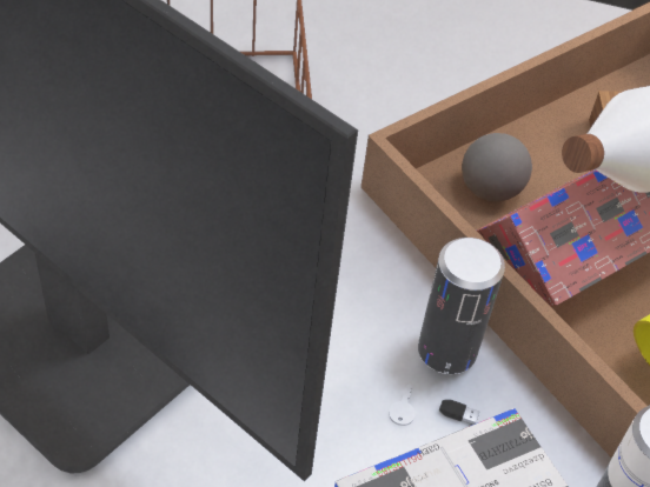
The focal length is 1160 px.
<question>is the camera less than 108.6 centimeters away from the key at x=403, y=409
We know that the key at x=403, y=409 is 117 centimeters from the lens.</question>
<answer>No</answer>
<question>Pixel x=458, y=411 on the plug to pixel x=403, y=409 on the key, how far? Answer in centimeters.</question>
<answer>5.5 centimeters</answer>
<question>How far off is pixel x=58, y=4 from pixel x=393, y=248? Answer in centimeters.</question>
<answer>It comes to 61.8 centimeters.</answer>
